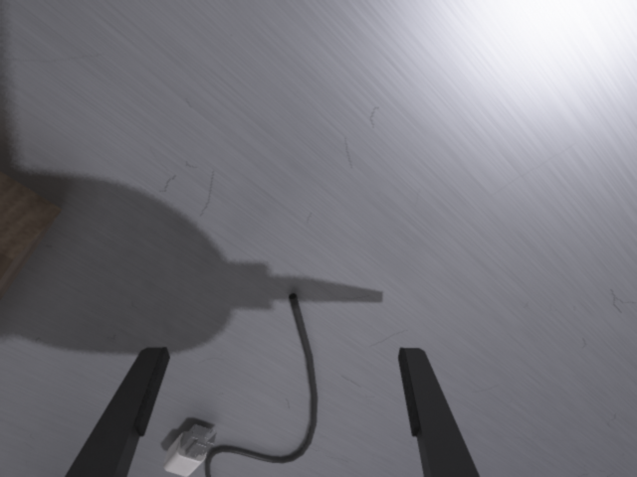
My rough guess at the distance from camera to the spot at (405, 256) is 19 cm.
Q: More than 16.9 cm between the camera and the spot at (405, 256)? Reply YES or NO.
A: NO
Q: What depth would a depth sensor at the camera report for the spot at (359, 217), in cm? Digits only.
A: 12.9
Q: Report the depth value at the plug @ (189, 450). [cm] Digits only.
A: 20.4
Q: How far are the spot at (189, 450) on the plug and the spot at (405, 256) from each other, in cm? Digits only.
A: 14.9
